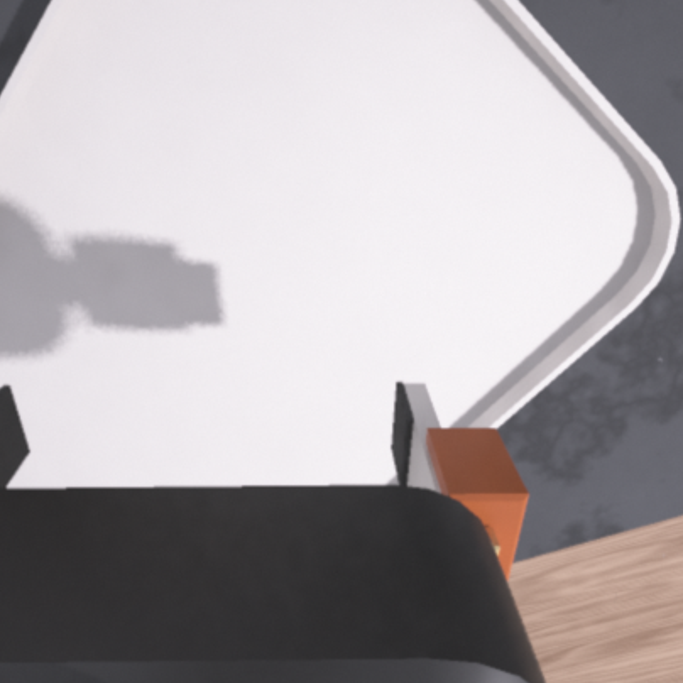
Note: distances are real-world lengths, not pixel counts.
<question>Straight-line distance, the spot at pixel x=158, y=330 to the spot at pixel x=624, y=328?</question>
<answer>That's roughly 0.196 m.</answer>
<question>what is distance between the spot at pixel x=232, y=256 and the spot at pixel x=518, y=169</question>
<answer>That's roughly 0.111 m.</answer>
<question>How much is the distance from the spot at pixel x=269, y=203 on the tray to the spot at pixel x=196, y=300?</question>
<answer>Around 0.049 m.</answer>
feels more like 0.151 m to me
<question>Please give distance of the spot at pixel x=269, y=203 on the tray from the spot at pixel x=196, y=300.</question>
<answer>Roughly 0.049 m in a straight line.</answer>
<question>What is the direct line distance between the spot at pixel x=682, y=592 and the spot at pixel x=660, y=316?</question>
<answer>Straight line: 0.169 m.</answer>
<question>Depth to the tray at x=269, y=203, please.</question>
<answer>0.214 m from the camera.</answer>
